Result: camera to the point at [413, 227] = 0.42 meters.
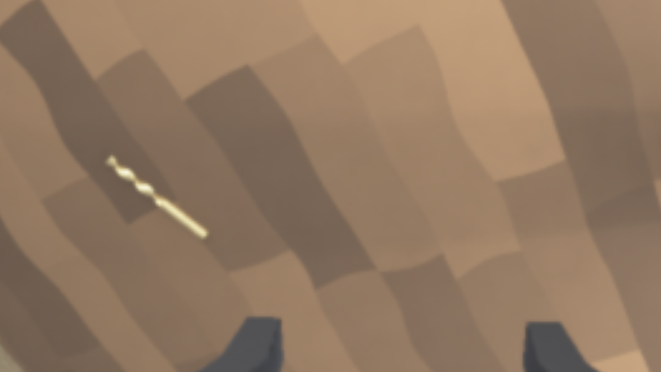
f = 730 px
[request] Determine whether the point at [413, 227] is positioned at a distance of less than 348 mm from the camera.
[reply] No
